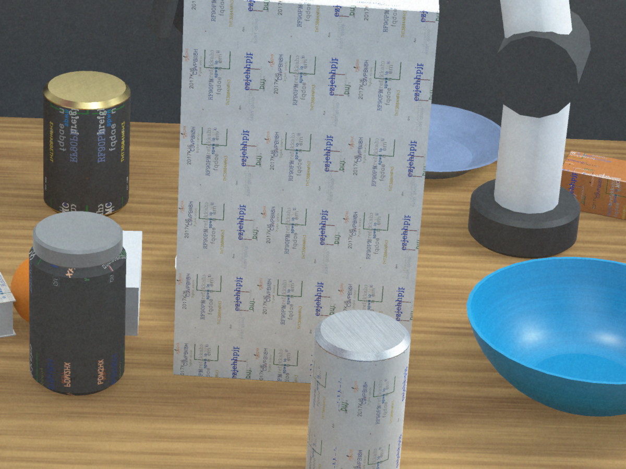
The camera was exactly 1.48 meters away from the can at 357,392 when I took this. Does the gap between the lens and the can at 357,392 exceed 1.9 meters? No
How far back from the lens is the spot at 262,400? Approx. 1.64 meters
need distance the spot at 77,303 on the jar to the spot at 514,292 Approx. 0.36 meters
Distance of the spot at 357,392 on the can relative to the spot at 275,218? Approx. 0.18 meters
